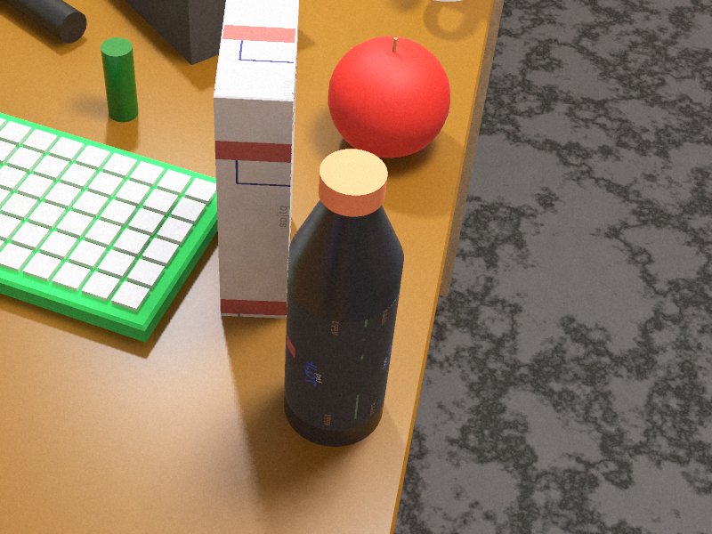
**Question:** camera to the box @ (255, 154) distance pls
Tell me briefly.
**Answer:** Close to 577 mm.

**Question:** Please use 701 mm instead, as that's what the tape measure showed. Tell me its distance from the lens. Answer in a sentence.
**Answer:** The depth is 701 mm.

